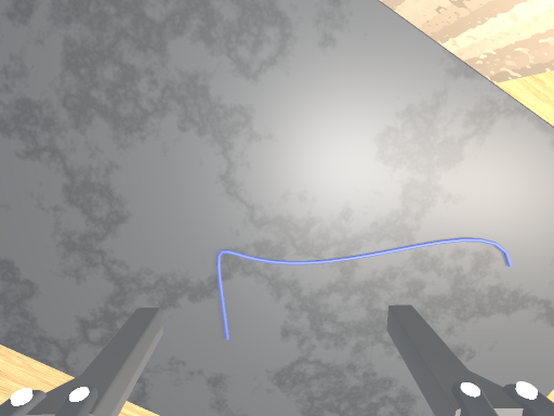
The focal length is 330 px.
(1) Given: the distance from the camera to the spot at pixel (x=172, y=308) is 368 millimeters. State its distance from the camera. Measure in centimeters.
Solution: 36.8 centimetres
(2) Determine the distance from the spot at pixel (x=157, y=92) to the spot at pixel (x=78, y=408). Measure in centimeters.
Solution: approximately 29.3 centimetres
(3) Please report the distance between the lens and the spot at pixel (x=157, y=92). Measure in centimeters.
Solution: approximately 31.9 centimetres
